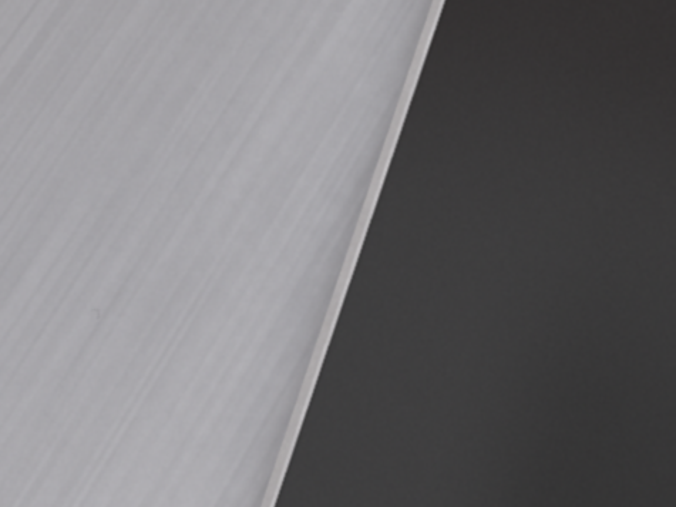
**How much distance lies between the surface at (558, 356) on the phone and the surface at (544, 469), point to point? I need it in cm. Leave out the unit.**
1.7

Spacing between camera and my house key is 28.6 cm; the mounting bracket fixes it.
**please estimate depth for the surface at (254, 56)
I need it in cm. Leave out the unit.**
27.2

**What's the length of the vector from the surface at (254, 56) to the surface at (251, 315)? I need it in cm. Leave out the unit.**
4.5

